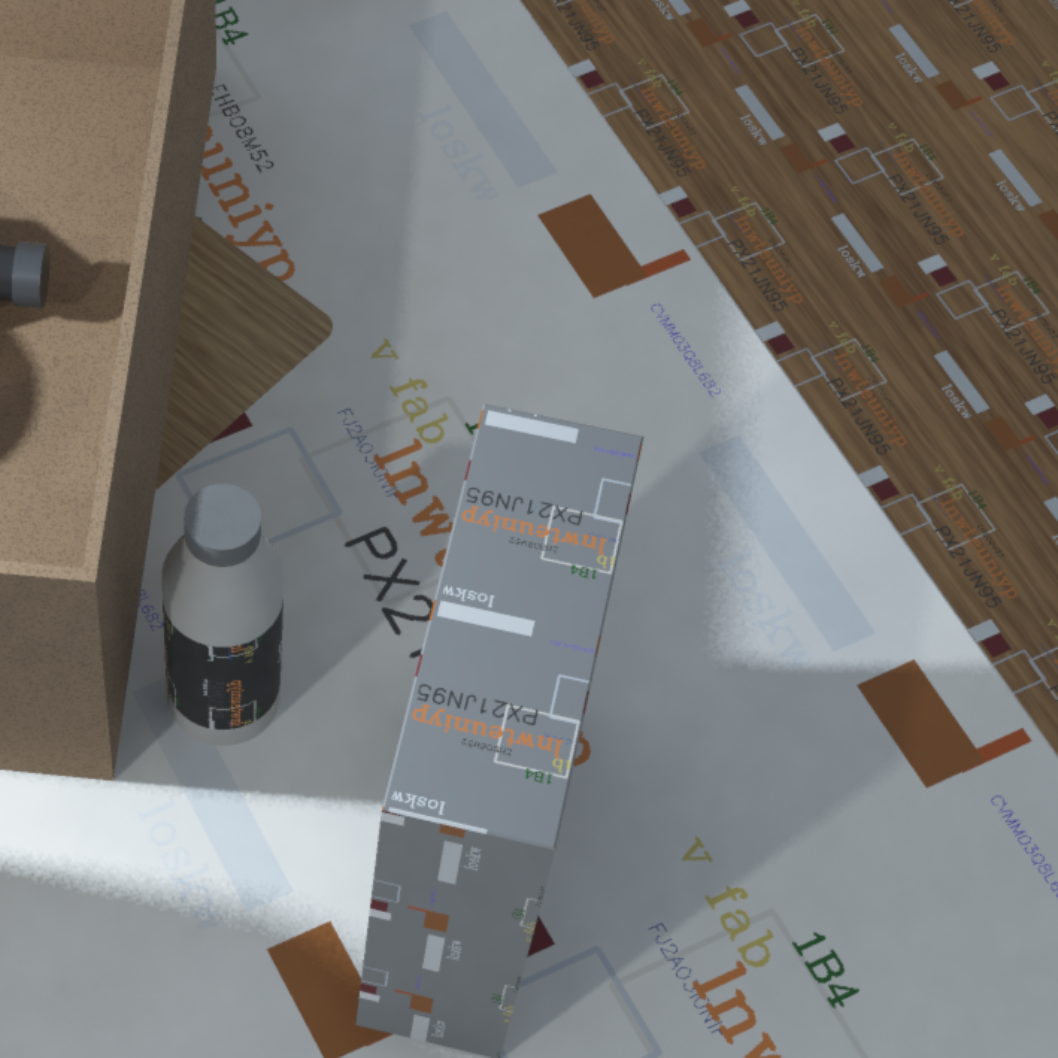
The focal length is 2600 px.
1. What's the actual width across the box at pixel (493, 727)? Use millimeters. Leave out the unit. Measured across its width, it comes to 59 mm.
59
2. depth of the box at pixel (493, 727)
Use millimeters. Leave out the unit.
895
